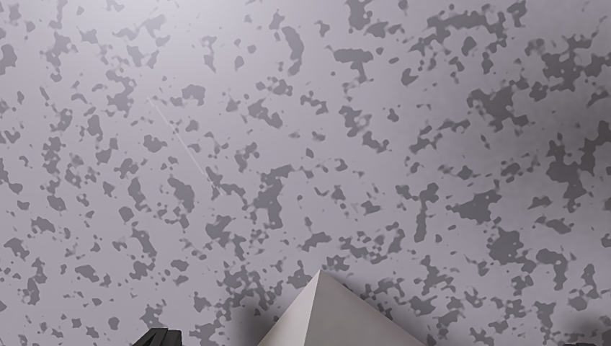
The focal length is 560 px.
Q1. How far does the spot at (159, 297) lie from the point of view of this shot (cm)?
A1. 12.4 cm.

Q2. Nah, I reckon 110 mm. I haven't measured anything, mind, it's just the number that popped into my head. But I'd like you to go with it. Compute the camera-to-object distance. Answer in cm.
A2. 12.4 cm.

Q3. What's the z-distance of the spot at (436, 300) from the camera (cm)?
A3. 11.7 cm.

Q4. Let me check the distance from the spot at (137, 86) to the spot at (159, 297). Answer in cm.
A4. 4.6 cm.

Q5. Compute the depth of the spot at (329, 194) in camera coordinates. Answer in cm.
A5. 11.4 cm.

